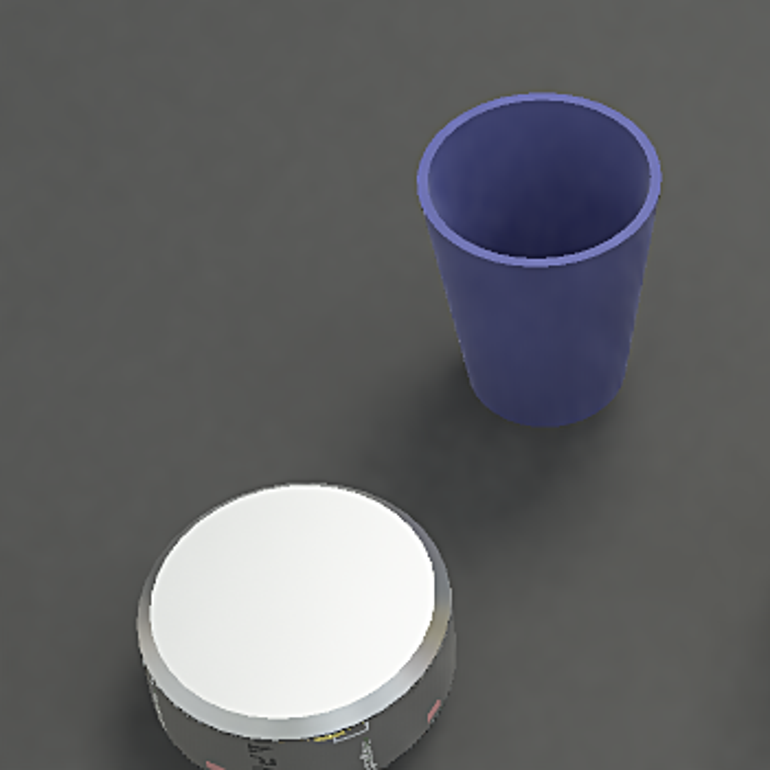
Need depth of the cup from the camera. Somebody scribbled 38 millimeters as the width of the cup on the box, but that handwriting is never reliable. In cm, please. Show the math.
Physical size ≈ 6.3 cm
Edges: (430, 237), (641, 278)
Size in pixels = √((641 - 430)² + (278 - 237)²) = 215 px
Focal length ≈ 2590 px
Depth = focal length × physical size / size in pixels = 2590 × 6.3 / 215 = 75.9 cm
